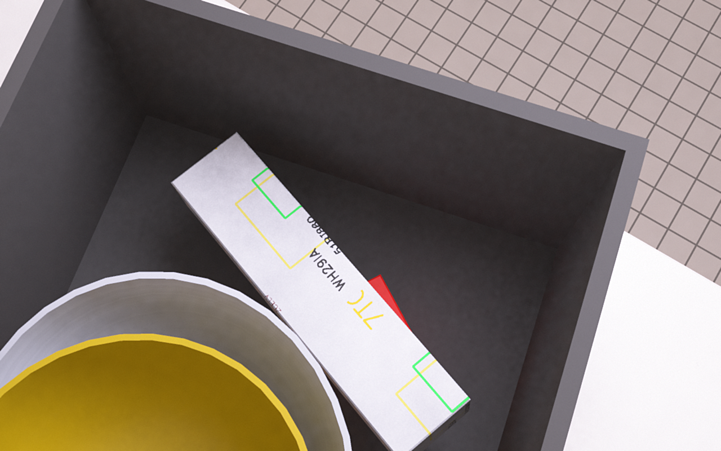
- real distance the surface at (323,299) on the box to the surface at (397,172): 10.6 cm
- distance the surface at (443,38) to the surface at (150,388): 119.1 cm
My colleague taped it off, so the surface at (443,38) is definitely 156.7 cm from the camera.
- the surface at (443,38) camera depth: 156.7 cm
